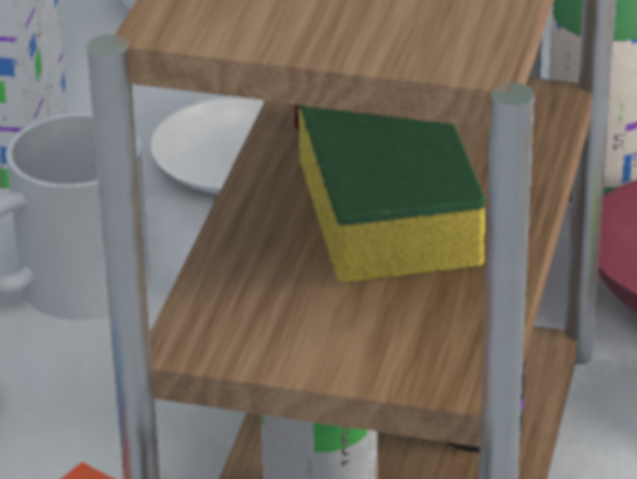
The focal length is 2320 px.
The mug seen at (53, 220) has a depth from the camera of 126.8cm.
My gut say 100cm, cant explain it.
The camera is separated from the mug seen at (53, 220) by 126.8cm.
